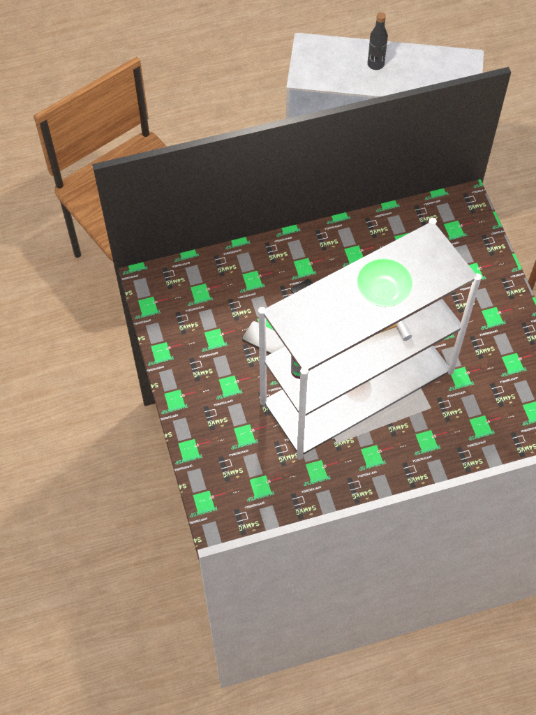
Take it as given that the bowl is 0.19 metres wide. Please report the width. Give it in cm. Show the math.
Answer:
Physical size ≈ 19.0 cm, as given
There's nothing to calculate: the width is 19.0 cm.
